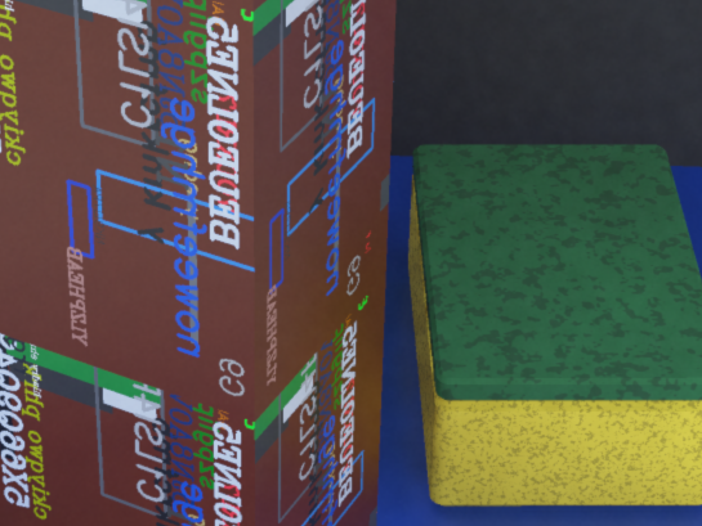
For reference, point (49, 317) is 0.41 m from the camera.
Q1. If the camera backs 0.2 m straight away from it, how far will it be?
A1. 0.61 m.

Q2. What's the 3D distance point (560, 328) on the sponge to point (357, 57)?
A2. 0.108 m.

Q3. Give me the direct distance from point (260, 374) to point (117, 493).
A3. 0.048 m.

